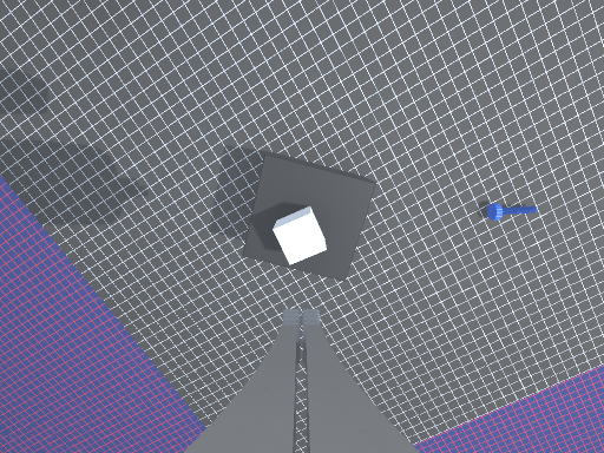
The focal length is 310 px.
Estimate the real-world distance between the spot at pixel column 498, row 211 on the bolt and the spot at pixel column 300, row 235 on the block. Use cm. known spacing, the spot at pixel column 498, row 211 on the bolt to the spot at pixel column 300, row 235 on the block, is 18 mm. Roughly 17.5 cm. The 18 mm figure must have the wrong number or unit.
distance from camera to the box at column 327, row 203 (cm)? 21.5 cm
